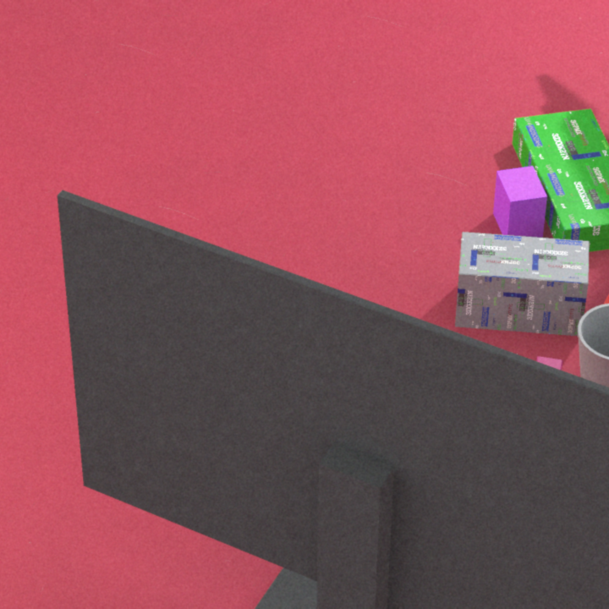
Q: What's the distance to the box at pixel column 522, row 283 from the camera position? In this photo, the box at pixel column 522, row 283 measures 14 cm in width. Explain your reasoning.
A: Physical span ≈ 14.0 cm (from the question)
Edges: (459, 279), (587, 288)
Span in the image = √((587 − 459)² + (288 − 279)²) = 128 px
Focal length ≈ 2210 px
Depth = focal length × physical span / span in the image = 2210 × 14.0 / 128 = 241.7 cm
